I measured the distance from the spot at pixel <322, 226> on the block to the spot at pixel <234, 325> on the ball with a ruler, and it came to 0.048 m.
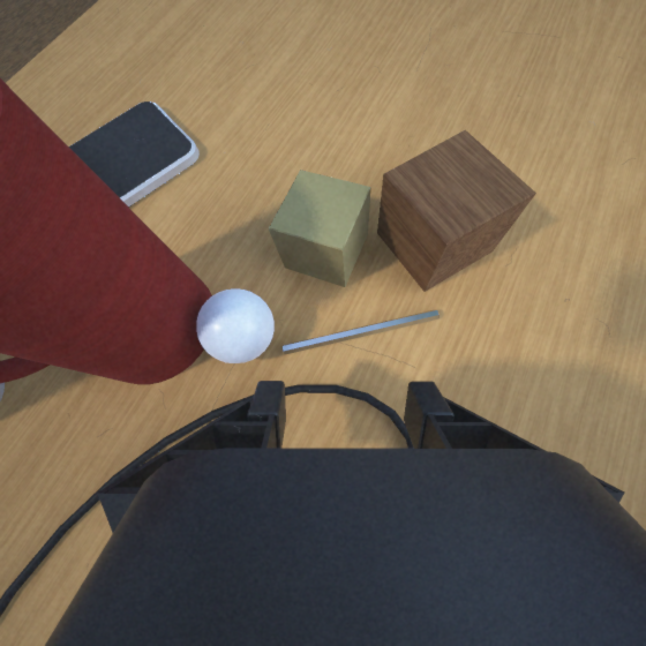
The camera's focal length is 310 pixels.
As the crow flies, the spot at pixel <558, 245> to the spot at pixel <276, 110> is 0.166 m.
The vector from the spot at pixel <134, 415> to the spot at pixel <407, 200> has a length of 0.136 m.
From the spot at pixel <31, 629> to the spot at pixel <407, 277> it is 0.188 m.
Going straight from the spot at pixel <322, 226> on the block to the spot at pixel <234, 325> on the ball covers 0.048 m.
